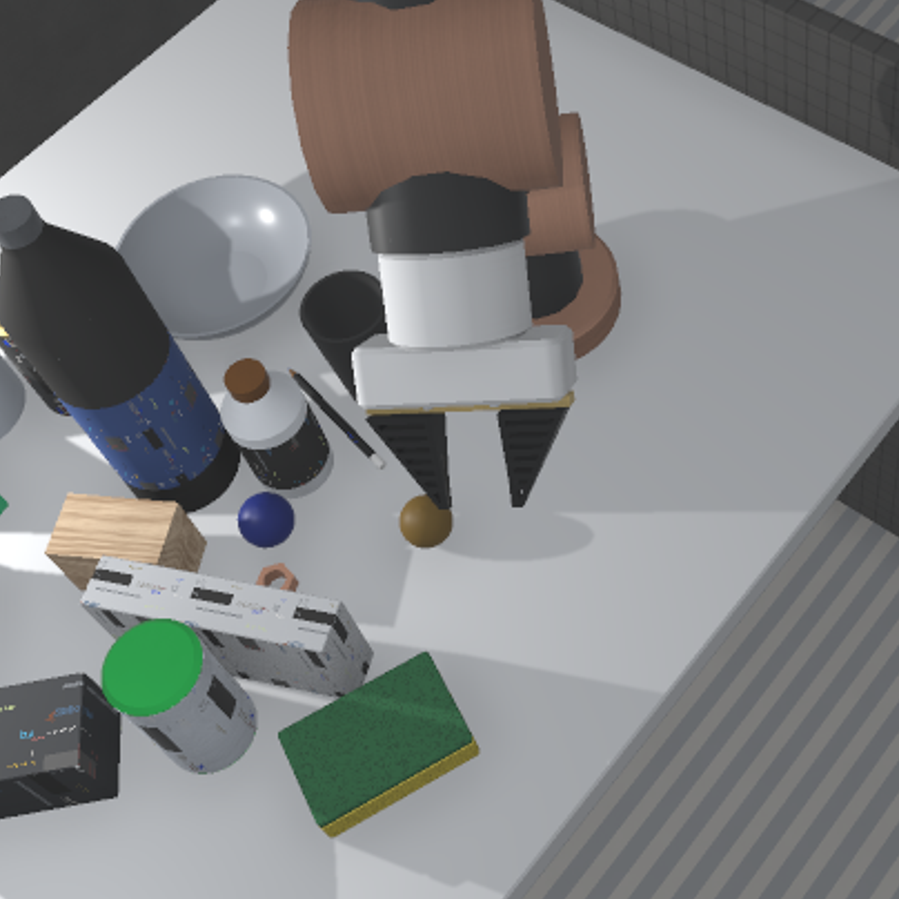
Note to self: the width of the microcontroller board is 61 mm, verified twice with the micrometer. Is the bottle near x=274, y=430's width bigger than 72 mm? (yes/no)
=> no
